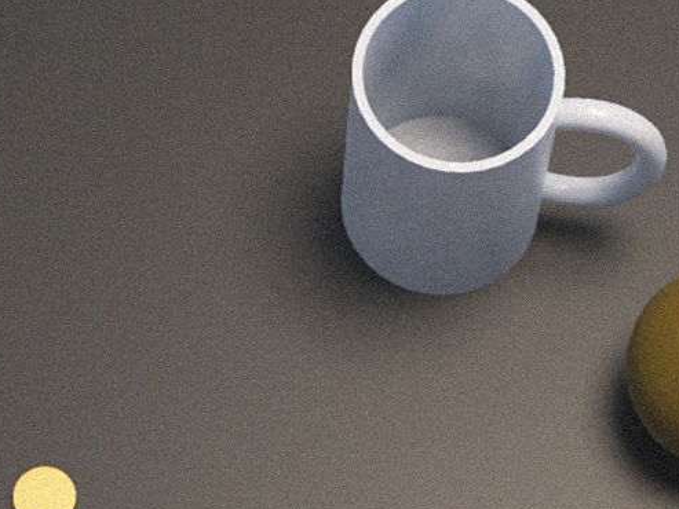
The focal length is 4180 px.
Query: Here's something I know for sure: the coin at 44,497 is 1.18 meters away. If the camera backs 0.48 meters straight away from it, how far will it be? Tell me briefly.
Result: That would be 1.66 meters.
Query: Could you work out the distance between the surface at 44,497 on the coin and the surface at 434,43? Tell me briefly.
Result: I get 0.17 meters.
